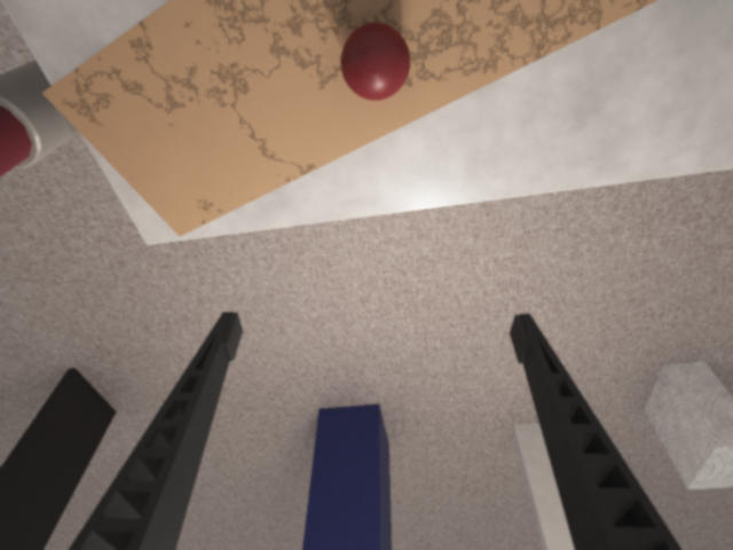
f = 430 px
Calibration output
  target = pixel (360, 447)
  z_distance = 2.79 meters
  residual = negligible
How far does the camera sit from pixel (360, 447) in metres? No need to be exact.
2.79
